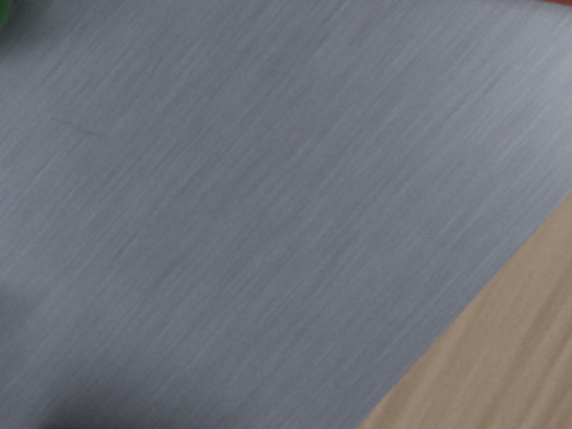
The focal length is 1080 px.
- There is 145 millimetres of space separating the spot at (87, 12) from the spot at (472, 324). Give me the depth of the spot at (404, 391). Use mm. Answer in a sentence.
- That's 329 millimetres.
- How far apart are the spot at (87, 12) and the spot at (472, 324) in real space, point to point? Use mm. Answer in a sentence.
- I'll go with the given 145 millimetres.
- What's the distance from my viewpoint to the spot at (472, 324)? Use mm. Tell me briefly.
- 327 millimetres from the camera.
